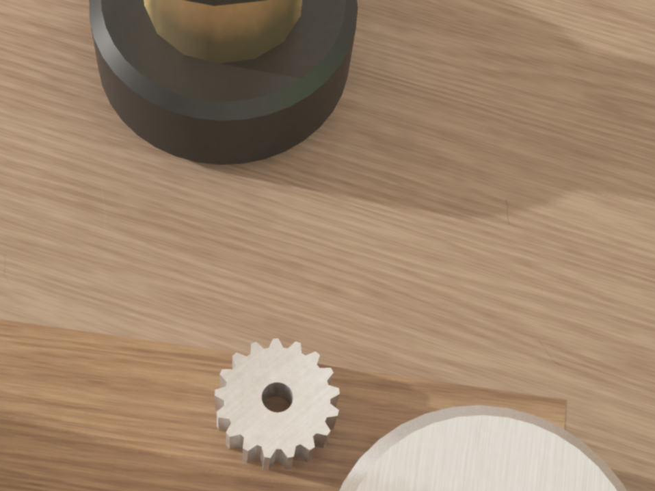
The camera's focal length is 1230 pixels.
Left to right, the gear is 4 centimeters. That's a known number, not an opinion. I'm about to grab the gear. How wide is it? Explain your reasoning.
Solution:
Real size ≈ 4.0 cm (as stated)
So the width is 4.0 cm.
